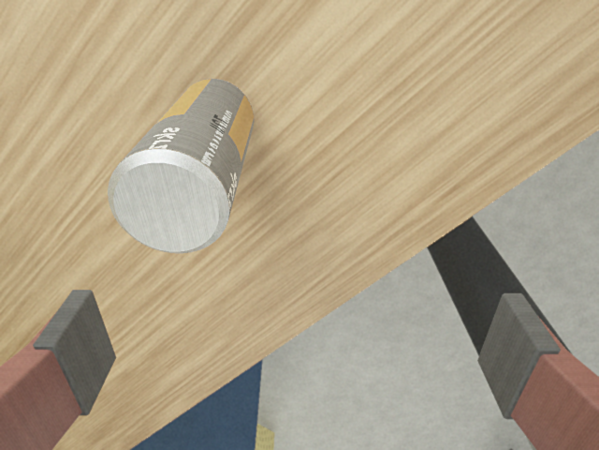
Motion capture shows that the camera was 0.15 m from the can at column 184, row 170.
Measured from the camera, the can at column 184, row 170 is 0.15 m away.
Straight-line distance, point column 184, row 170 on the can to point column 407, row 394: 2 m.
